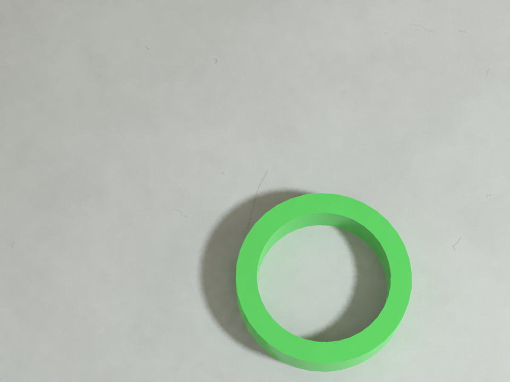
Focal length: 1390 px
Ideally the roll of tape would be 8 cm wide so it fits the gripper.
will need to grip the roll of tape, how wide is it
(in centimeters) For the roll of tape, the width is 9.9 cm.
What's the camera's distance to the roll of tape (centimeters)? The camera is separated from the roll of tape by 80.5 cm.
